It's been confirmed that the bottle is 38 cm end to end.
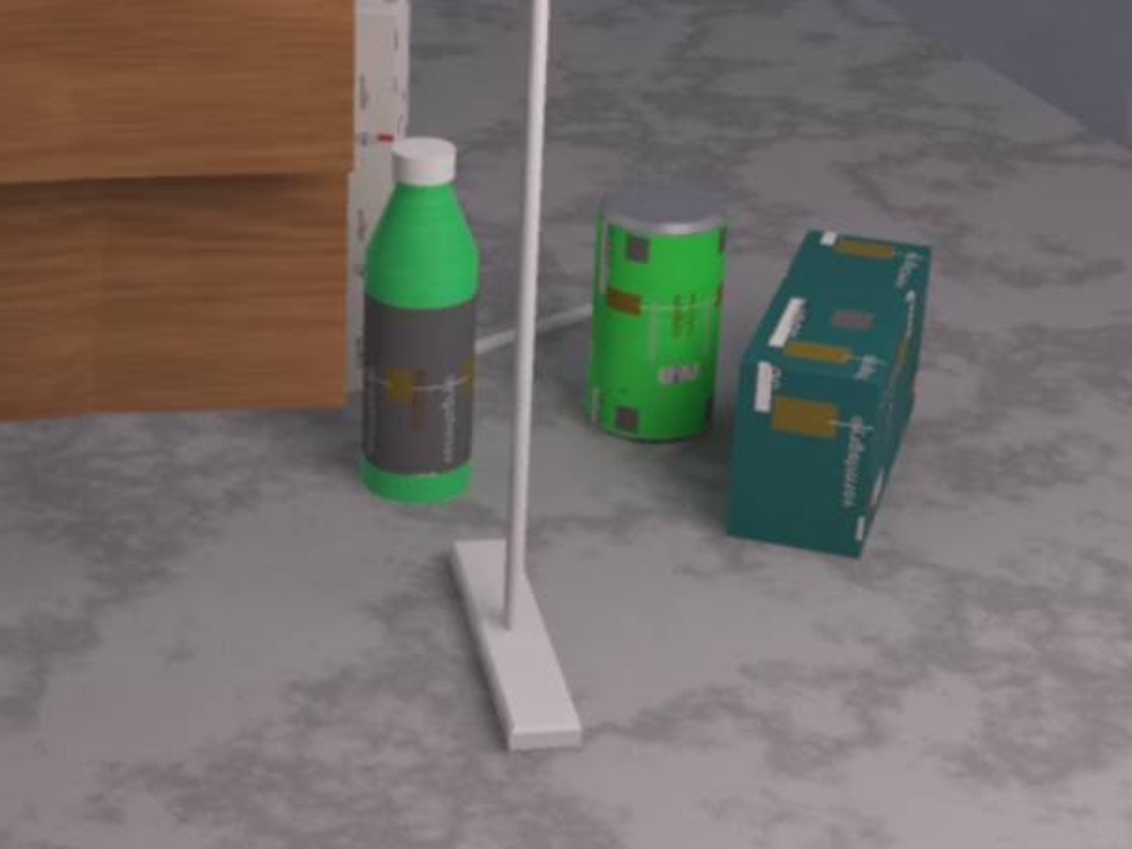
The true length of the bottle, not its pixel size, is 38 cm.
